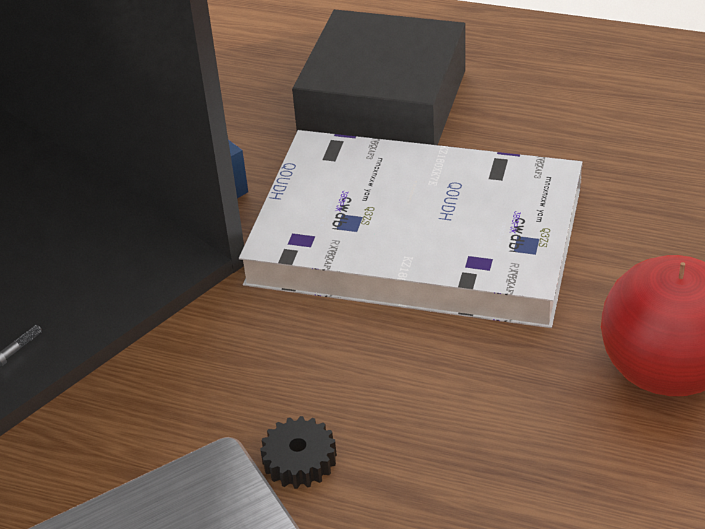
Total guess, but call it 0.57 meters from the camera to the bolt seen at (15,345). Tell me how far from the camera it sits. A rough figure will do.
About 0.8 meters.
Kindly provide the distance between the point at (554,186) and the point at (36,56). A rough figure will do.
About 0.36 meters.
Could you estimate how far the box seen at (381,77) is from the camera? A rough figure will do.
About 0.94 meters.
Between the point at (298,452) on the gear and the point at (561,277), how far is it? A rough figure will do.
About 0.21 meters.
